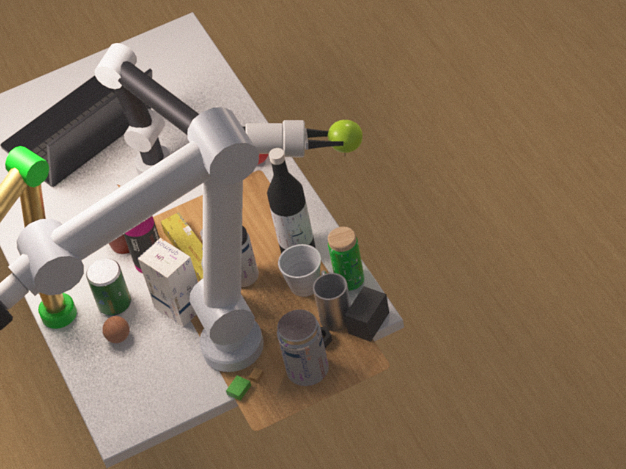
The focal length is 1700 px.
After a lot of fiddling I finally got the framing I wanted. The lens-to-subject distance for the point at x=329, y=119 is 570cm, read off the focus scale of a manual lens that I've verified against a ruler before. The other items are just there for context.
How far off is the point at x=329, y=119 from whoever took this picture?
570cm.
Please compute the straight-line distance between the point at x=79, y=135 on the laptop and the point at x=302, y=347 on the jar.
94cm.
